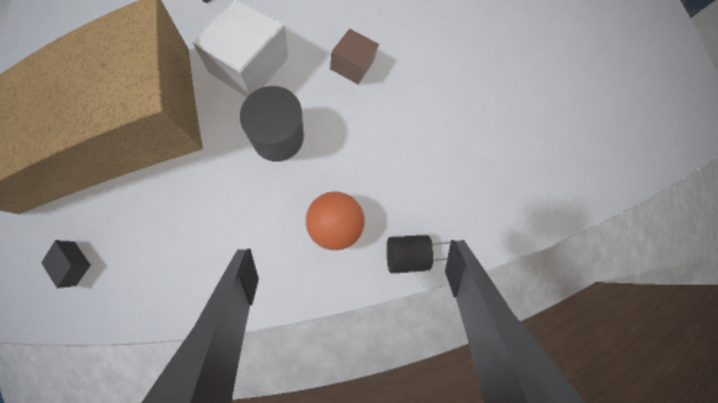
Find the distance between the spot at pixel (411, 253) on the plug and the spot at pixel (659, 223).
about 1663 mm
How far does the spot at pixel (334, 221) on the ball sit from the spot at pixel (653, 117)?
about 479 mm
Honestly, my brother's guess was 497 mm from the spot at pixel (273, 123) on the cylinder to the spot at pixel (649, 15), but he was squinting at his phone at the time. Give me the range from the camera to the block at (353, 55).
about 250 mm
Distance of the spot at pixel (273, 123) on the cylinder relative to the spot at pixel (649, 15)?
about 699 mm
